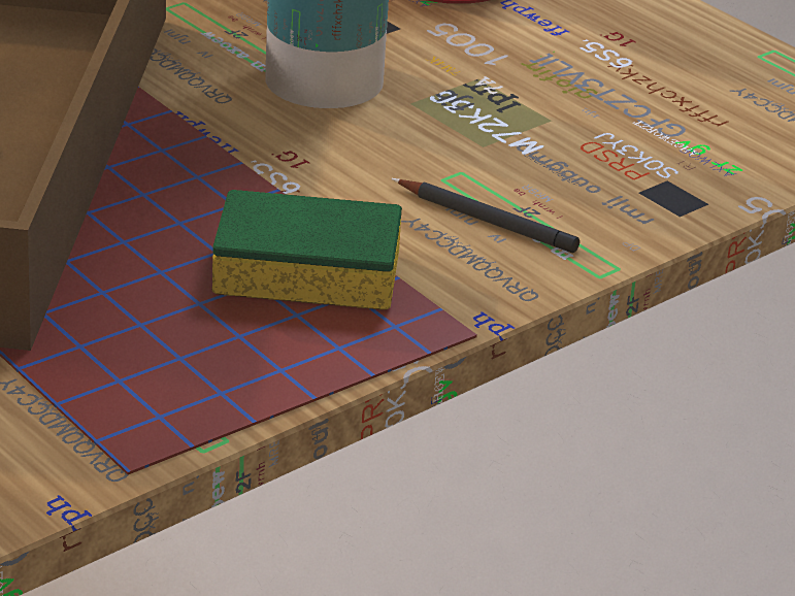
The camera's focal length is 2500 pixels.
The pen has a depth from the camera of 1.45 meters.
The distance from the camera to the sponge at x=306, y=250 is 1.36 meters.
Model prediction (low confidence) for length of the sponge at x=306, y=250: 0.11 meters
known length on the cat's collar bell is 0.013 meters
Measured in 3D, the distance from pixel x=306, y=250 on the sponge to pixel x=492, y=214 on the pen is 0.14 meters.
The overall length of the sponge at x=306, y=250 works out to 0.1 meters.
